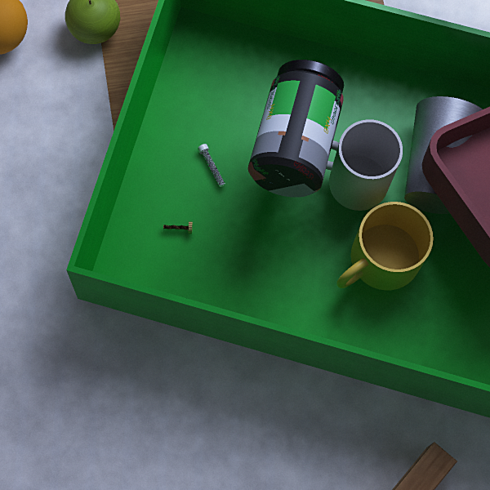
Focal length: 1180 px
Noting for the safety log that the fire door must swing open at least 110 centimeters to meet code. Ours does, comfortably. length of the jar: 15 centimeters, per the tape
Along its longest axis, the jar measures 15 centimeters.
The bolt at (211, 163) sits 141 centimeters from the camera.
